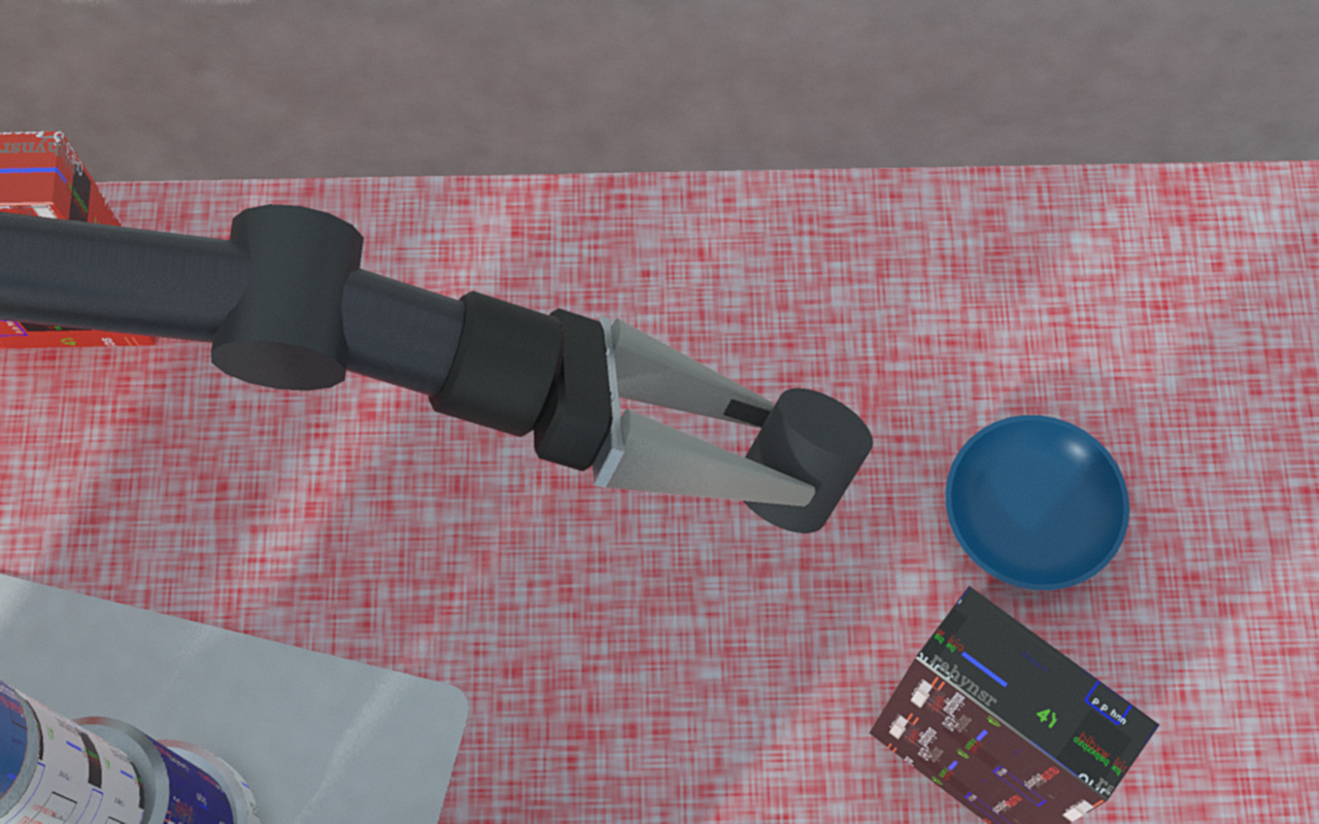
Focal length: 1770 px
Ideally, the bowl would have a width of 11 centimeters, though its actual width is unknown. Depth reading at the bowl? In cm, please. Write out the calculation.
Physical span ~ 9.1 cm
Endpoints: (946, 502), (1128, 502)
Span in the image = 1128 - 946 = 182 px
Depth = focal length * physical span / span in the image = 1770 * 9.1 / 182 = 88.5 cm
